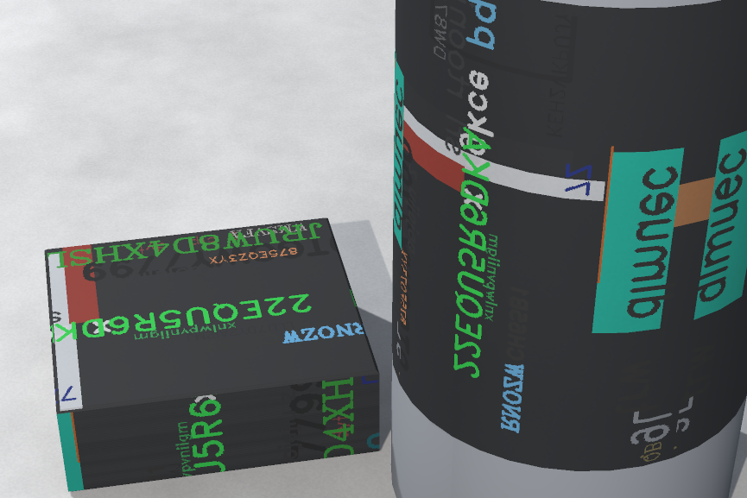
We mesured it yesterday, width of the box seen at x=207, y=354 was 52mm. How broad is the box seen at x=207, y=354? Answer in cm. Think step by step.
Physical size ≈ 5.2 cm (your figure)
Answer: 5.2 cm
